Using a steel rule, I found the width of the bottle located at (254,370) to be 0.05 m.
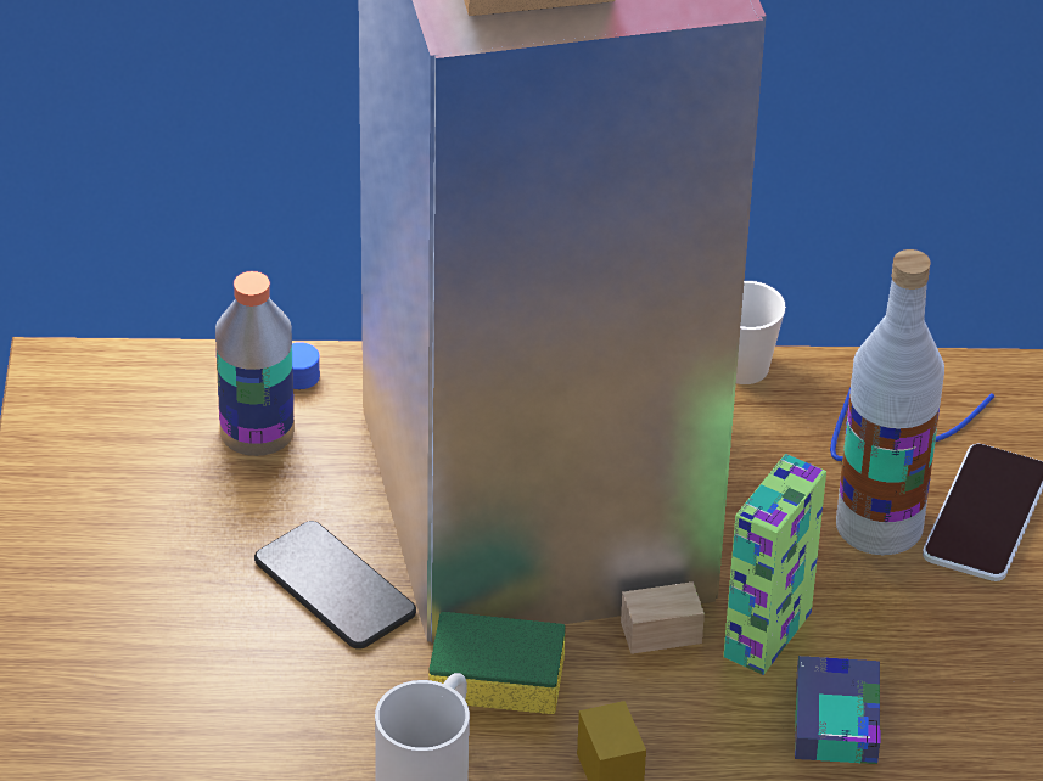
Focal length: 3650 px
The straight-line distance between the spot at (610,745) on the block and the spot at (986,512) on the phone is 0.35 m.
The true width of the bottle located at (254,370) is 0.05 m.
